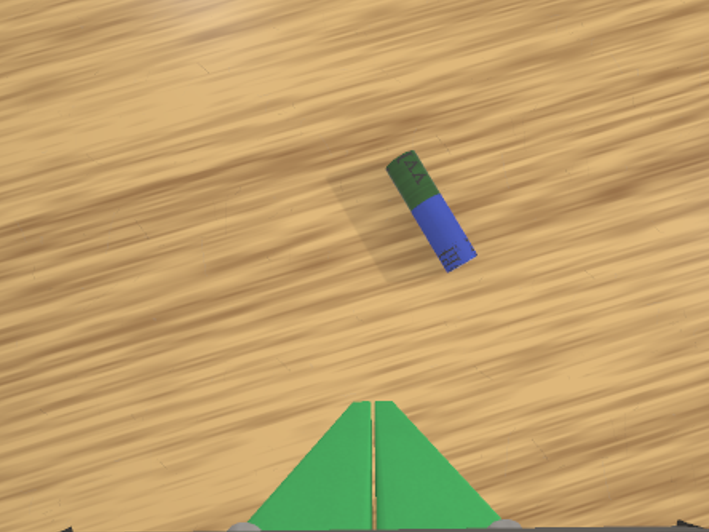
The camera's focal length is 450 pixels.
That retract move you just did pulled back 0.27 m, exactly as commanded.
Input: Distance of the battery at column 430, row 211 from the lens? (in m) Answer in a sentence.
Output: It's about 0.231 m away.
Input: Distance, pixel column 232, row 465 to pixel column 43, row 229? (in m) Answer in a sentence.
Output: The distance is about 0.163 m.
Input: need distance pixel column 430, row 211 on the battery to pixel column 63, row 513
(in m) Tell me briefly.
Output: 0.244 m
